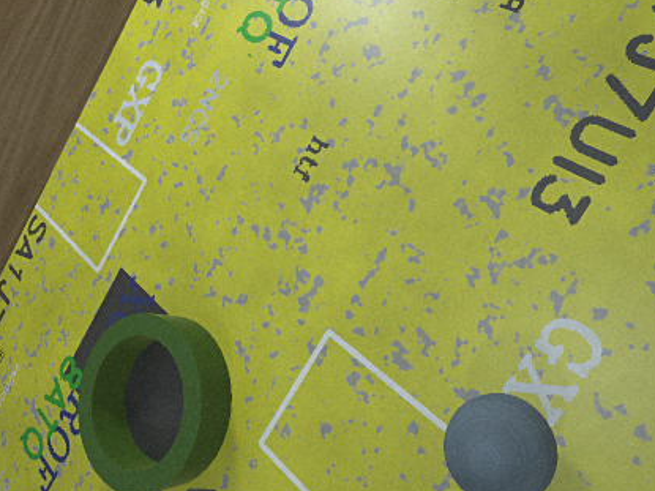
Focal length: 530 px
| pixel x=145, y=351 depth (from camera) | 14 inches |
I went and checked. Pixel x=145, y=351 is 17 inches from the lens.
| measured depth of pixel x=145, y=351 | 17 inches |
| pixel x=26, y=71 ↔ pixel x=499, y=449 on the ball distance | 26 inches |
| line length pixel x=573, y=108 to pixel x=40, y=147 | 25 inches |
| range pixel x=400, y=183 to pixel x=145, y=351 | 10 inches |
